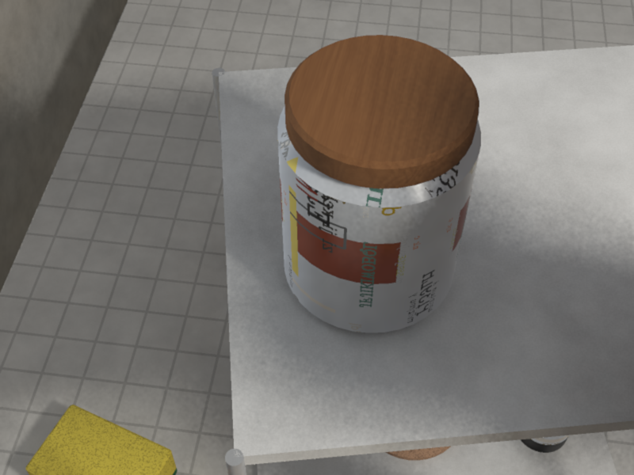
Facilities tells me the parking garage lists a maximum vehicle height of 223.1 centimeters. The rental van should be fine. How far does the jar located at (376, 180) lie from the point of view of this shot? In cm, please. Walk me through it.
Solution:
Real size ≈ 8.0 cm
Endpoints: (280, 188), (473, 179)
Size in the image = √((473 − 280)² + (188 − 179)²) = 193 px
Focal length ≈ 870 px
Depth = focal length × real size ÷ size in the image = 870 × 8.0 ÷ 193 = 36.1 cm
